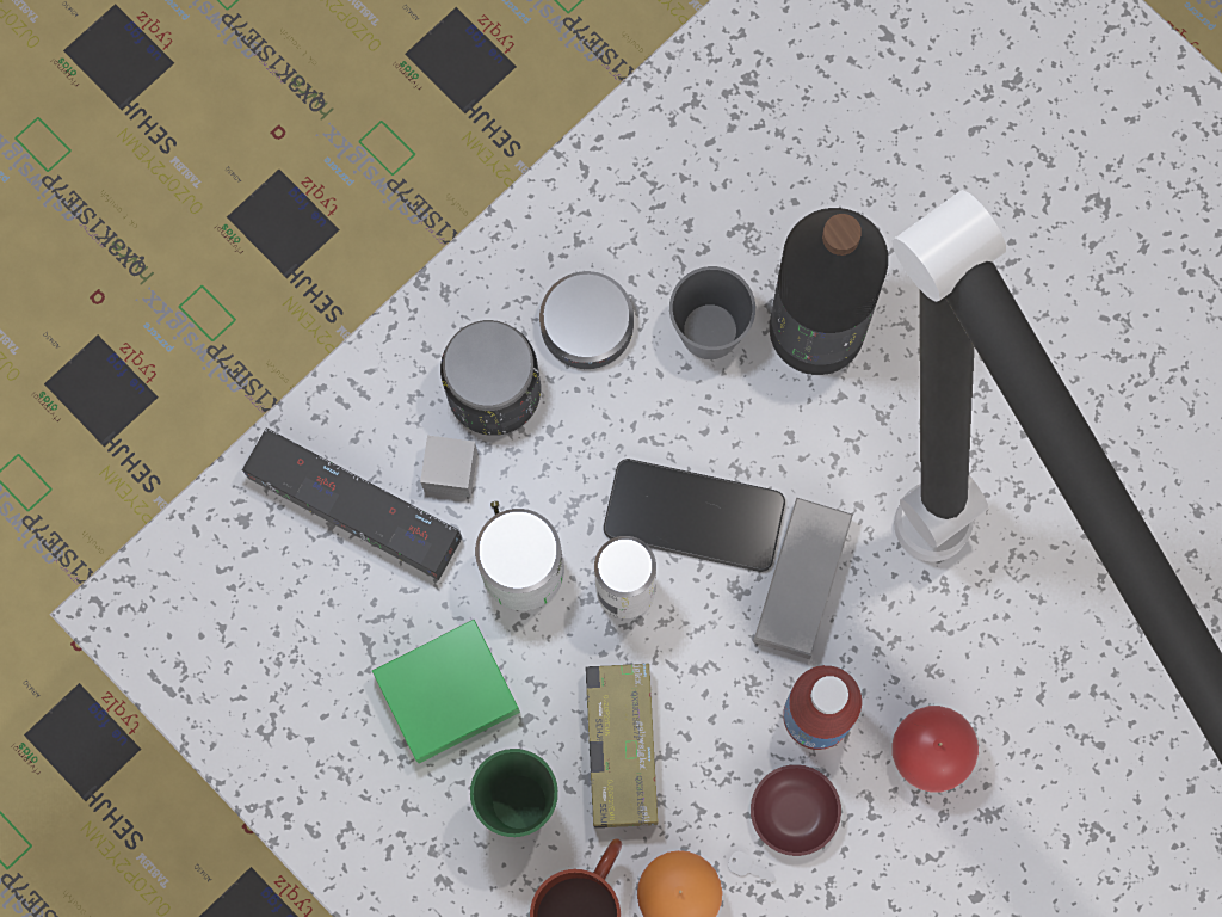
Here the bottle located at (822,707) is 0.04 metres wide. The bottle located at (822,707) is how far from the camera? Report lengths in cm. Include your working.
Real span = 4.0 cm (as stated)
Edges: (792, 688), (851, 727)
Span in pixels = √((851 − 792)² + (727 − 688)²) = 71 px
Focal length ≈ 2710 px
Depth = focal length × real span / span in pixels = 2710 × 4.0 / 71 = 152.7 cm
